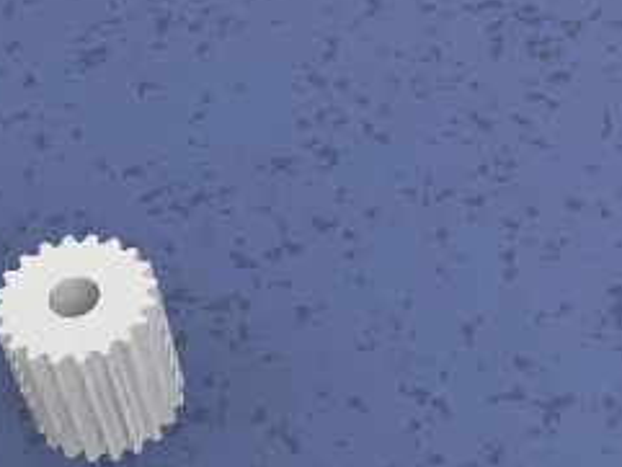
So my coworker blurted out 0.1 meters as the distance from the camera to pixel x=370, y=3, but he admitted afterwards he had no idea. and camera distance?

Its depth is about 0.27 meters.

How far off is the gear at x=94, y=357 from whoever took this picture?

I'd say 0.19 meters.

